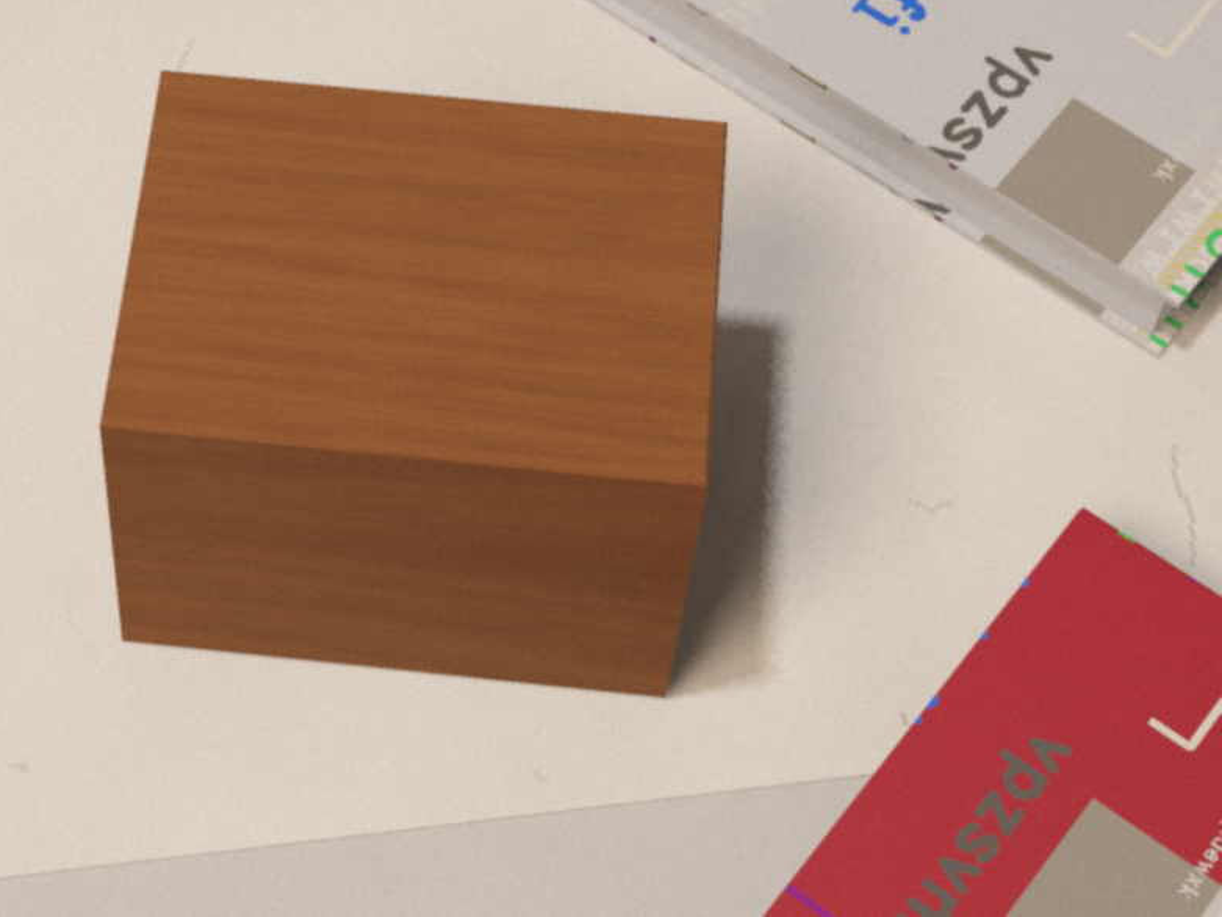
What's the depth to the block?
Roughly 12.4 in

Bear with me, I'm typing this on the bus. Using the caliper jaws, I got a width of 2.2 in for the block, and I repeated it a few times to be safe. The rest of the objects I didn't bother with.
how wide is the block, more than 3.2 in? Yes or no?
No

